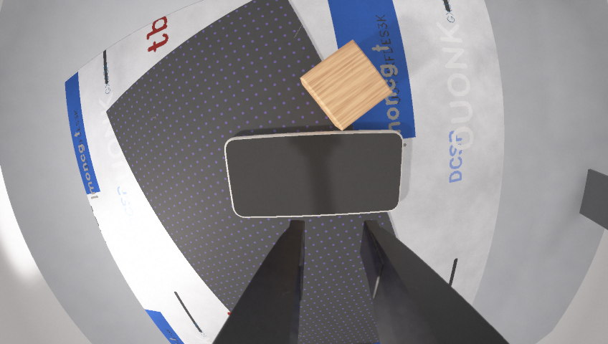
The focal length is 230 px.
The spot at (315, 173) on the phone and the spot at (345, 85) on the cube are 83 mm apart.
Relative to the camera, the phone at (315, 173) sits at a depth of 202 mm.
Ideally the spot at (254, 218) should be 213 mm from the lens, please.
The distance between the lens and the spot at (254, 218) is 225 mm.
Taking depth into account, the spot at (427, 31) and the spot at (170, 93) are 256 mm apart.
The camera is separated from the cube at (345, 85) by 146 mm.
